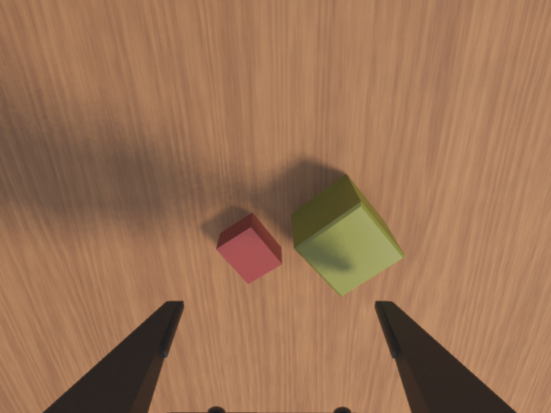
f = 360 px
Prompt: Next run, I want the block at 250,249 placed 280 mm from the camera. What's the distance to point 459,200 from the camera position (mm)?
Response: 209 mm

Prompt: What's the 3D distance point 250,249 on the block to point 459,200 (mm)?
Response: 125 mm

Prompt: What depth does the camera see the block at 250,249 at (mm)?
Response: 202 mm

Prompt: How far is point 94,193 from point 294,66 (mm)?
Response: 132 mm

